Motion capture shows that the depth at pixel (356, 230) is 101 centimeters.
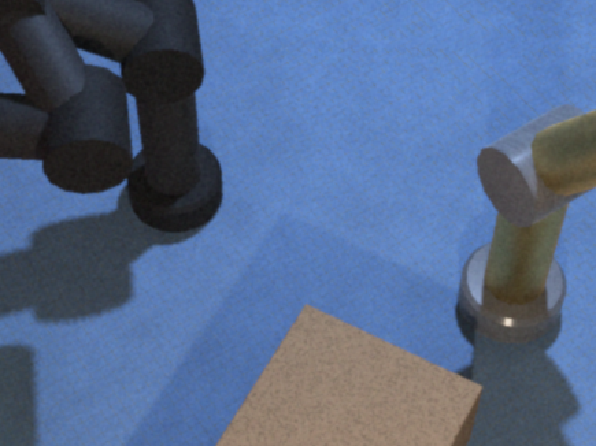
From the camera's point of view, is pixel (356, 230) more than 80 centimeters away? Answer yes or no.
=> Yes
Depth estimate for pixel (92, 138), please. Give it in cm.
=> 79 centimeters
